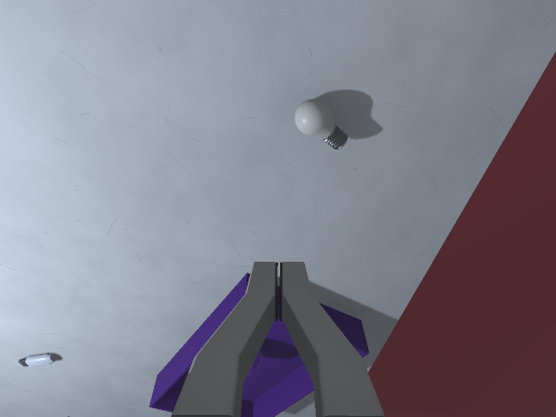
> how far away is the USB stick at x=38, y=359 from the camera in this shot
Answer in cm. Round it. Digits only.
43
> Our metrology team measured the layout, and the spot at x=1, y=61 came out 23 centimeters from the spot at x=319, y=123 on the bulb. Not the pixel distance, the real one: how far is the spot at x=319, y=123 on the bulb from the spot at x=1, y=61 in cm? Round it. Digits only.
23
